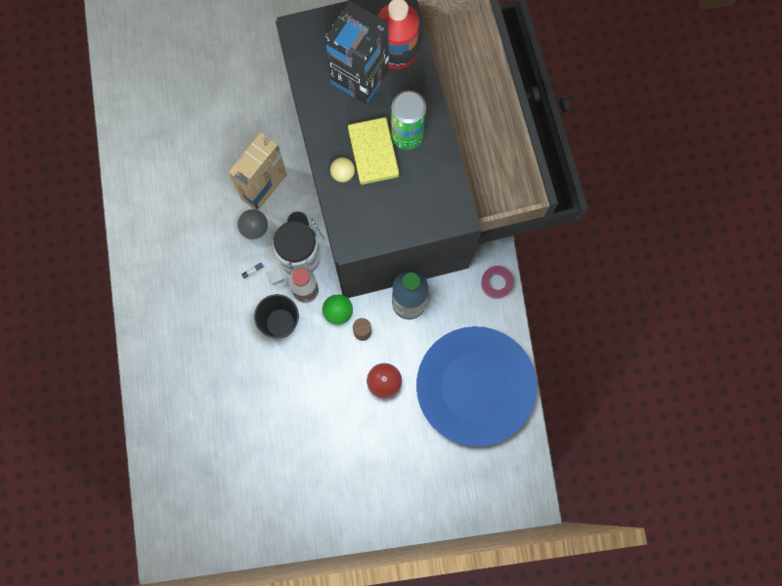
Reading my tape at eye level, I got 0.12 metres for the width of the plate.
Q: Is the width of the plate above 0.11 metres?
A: yes
